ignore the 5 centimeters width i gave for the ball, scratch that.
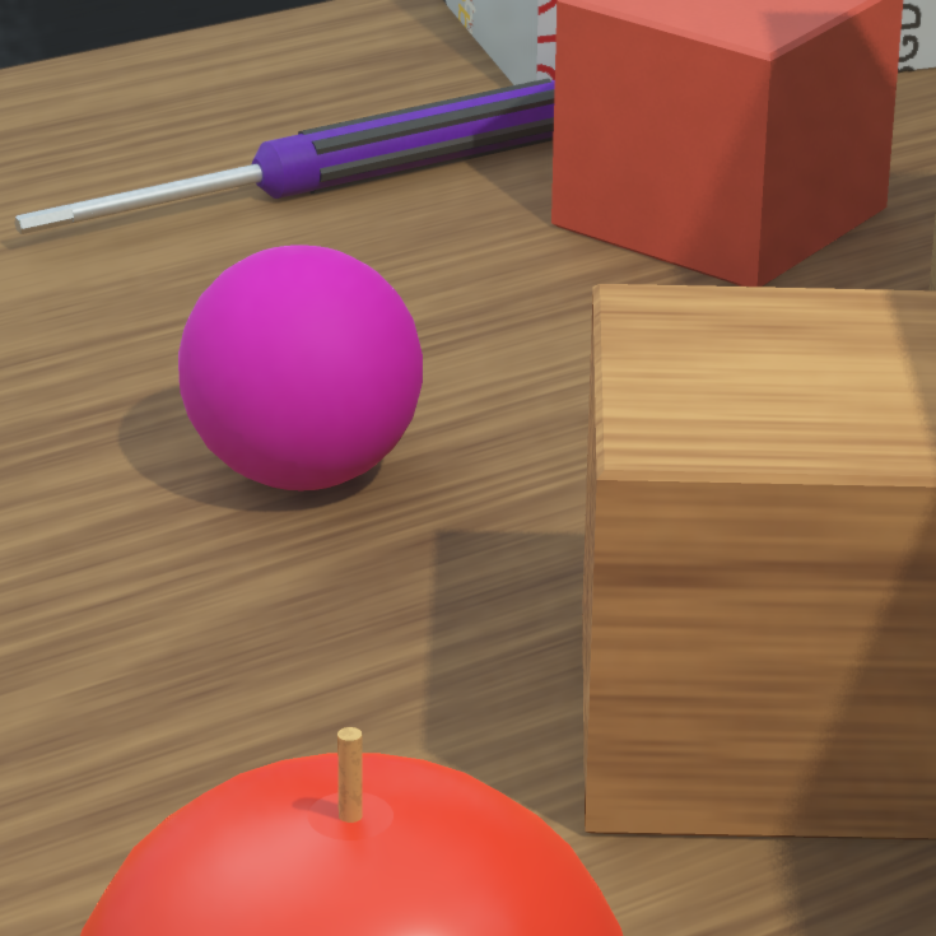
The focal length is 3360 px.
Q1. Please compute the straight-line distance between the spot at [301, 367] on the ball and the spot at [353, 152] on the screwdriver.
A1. 12.6 centimeters

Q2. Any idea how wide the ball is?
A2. 3.7 centimeters

